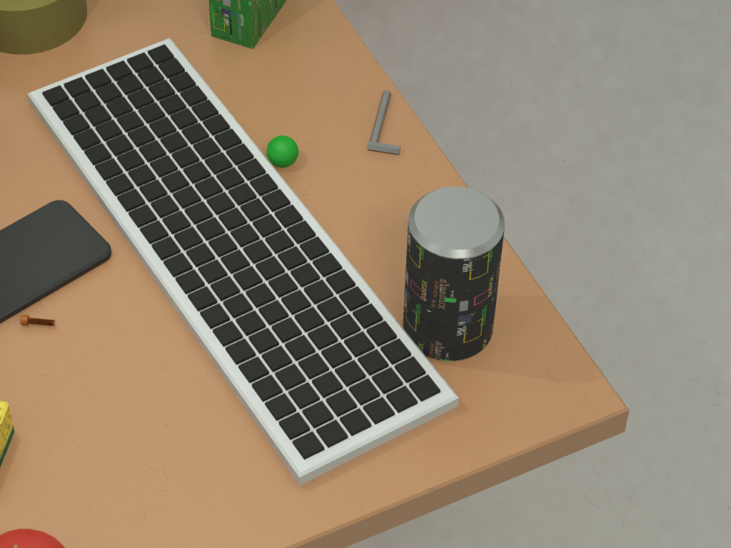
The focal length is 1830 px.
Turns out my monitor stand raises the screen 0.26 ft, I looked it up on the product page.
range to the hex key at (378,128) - 4.8 ft
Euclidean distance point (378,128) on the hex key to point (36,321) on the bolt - 1.1 ft
